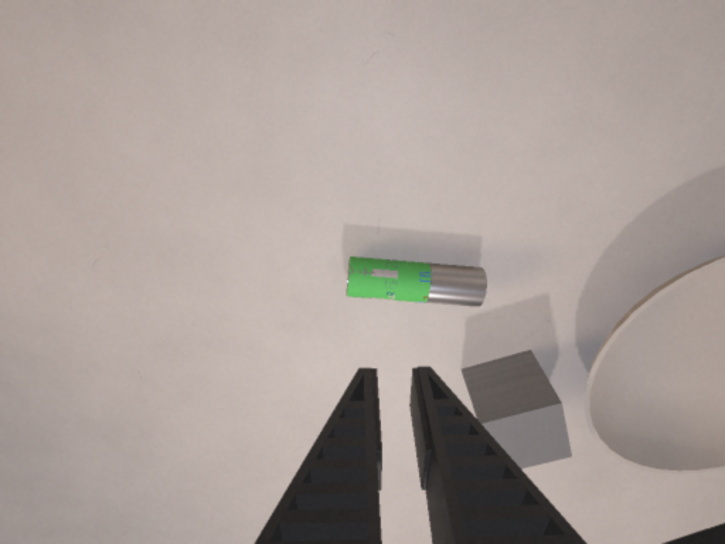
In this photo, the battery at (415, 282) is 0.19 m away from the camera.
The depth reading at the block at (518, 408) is 0.202 m.
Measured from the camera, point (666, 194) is 0.191 m away.
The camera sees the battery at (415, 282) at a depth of 0.19 m.
